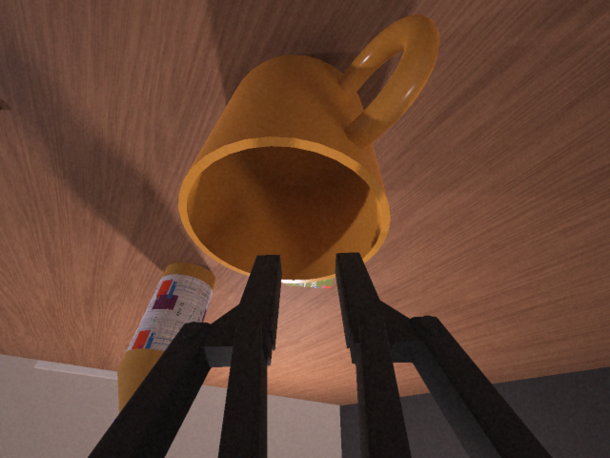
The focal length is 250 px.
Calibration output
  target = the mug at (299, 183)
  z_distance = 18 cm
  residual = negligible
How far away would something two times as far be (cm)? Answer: 36 cm.
